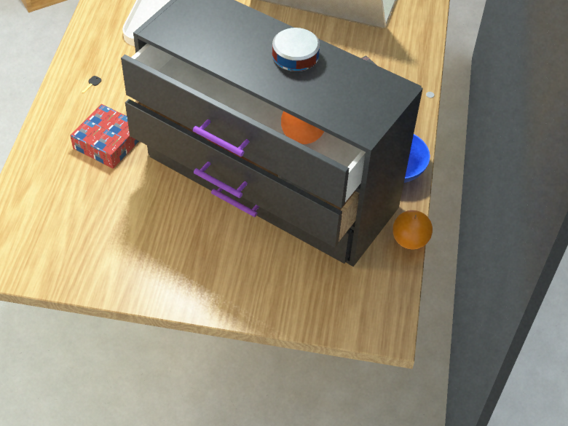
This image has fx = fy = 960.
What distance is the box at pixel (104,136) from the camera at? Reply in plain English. That's 6.6 ft.
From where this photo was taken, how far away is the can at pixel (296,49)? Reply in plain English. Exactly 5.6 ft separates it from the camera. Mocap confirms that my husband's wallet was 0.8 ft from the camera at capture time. From what you told me, 5.6 ft.
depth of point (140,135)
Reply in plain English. It's 6.2 ft away.
